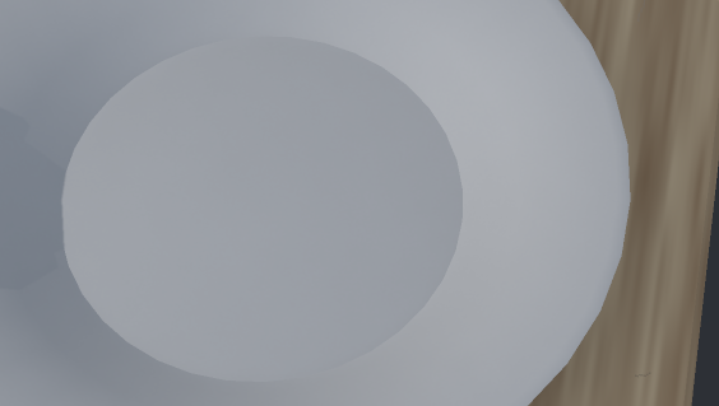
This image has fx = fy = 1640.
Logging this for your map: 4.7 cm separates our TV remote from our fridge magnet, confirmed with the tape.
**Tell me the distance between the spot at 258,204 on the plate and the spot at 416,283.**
4.4 cm

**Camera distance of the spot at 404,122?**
41.1 cm

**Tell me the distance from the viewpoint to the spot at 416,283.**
38.8 cm

